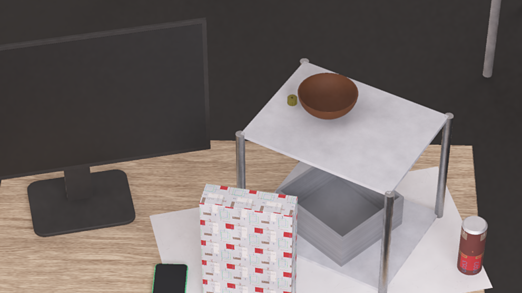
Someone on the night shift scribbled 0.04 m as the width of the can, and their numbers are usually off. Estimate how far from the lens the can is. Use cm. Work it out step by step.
Physical size ≈ 5.1 cm
Endpoints: (459, 244), (484, 247)
Size in the image = √((484 - 459)² + (247 - 244)²) = 25 px
Focal length ≈ 1660 px
Depth = focal length · physical size / size in the image = 1660 · 5.1 / 25 = 338.6 cm
